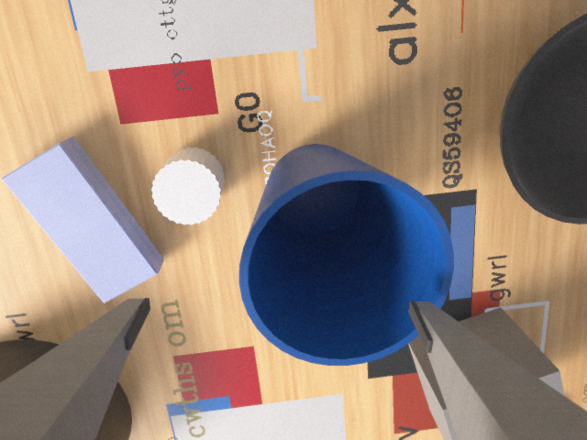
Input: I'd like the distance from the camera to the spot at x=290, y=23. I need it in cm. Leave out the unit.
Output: 22.2
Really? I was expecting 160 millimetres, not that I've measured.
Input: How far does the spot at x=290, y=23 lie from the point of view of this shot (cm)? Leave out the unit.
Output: 22.2
